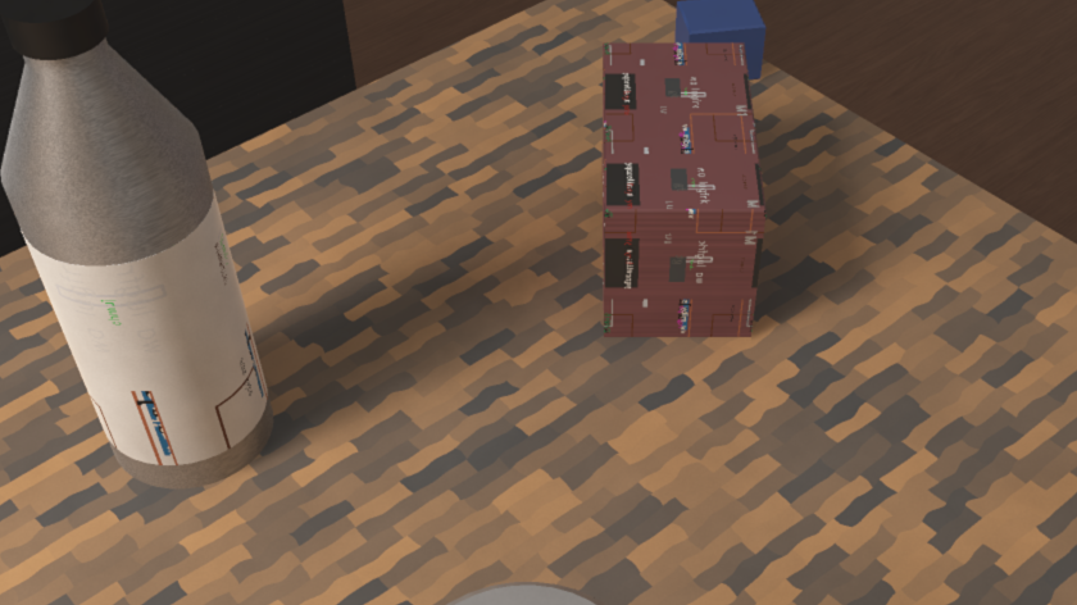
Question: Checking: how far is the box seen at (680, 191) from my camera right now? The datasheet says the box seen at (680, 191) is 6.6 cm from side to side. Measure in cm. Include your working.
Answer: True span ~ 6.6 cm (your figure)
Opposite edges: (603, 189), (762, 189)
Apparent span = 762 - 603 = 159 px
Focal length ~ 1360 px
Distance from the camera = focal length * true span / apparent span = 1360 * 6.6 / 159 = 56.5 cm
